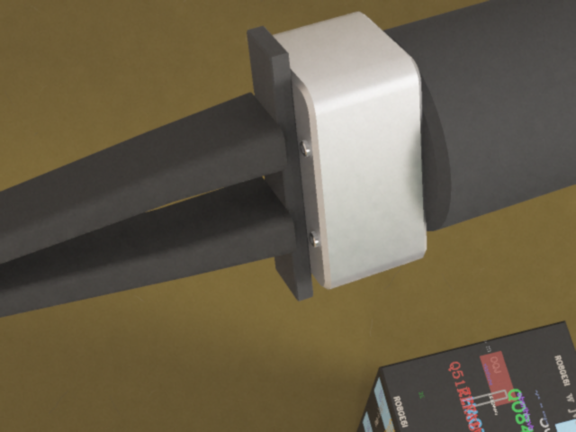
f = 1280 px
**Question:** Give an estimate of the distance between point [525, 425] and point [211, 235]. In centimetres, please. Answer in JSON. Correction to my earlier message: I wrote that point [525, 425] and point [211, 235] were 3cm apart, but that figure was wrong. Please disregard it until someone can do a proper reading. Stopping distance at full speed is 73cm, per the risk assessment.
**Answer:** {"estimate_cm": 12}

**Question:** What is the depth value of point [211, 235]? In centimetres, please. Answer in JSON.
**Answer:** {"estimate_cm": 39}

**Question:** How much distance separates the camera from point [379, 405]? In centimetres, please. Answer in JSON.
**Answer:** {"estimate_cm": 45}

